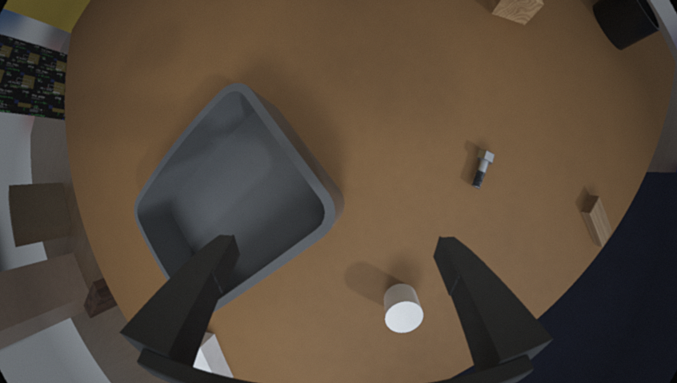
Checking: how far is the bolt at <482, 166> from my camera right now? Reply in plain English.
Depth: 15.5 centimetres.
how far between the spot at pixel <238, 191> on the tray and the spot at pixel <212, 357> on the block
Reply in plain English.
About 18.8 centimetres apart.
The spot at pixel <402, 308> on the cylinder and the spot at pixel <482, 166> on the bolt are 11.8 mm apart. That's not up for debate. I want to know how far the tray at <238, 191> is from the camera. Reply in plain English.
18.9 centimetres or so.
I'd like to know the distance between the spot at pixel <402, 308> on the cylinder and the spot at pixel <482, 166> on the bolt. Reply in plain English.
Roughly 11.8 centimetres. The 11.8 mm figure must have the wrong number or unit.
